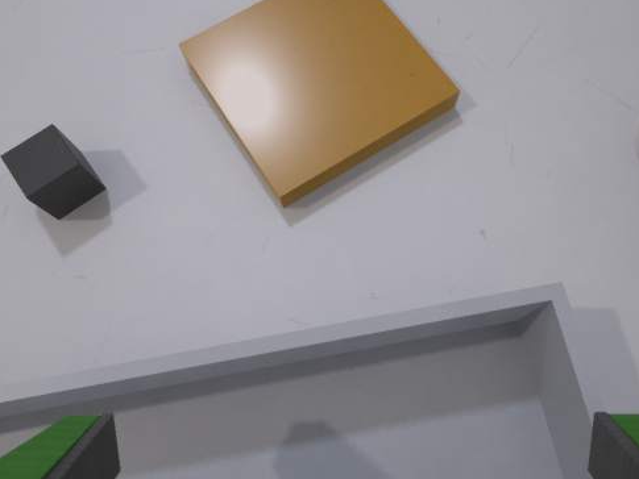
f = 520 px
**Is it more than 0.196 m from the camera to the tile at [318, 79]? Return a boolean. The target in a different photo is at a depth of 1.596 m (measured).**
False

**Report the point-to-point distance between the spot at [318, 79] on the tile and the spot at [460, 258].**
0.073 m

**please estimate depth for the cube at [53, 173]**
0.153 m

